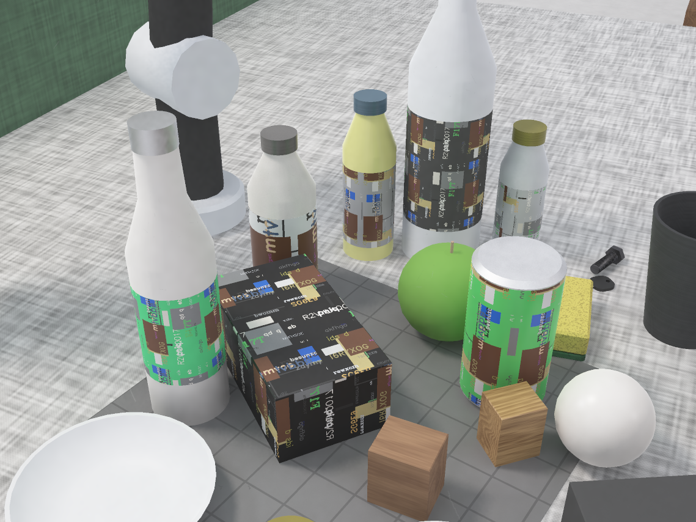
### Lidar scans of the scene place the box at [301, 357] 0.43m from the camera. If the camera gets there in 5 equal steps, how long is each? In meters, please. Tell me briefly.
That would be 0.086m.

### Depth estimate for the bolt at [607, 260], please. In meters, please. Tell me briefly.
Seen from the camera, the bolt at [607, 260] lies at a depth of 0.577m.

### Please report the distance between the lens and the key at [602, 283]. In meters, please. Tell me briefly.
Along the camera's viewing axis, the key at [602, 283] is 0.564m out.

